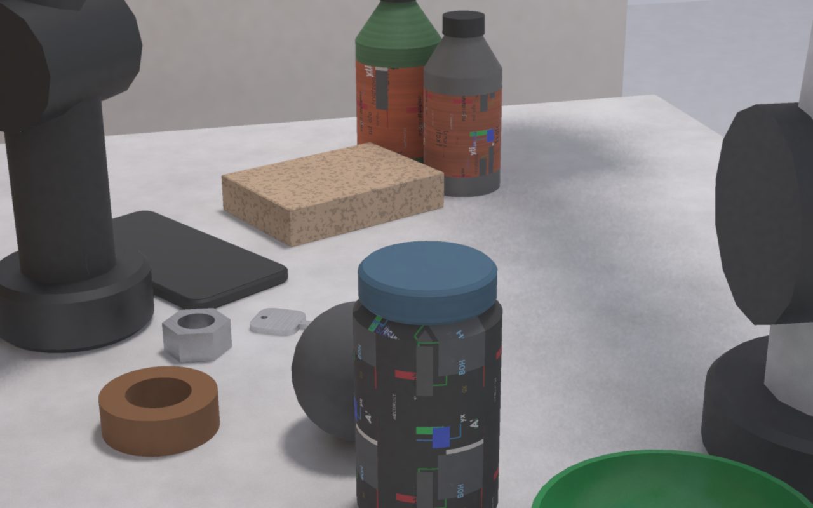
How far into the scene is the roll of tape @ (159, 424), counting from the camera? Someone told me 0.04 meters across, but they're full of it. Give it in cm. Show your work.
Real span ~ 5.6 cm
Opposite edges: (100, 417), (218, 405)
Span in the image = sqrt((218 - 100)**2 + (417 - 405)**2) = 119 px
Focal length ~ 1360 px
Depth = focal length * real span / span in the image = 1360 * 5.6 / 119 = 64.0 cm
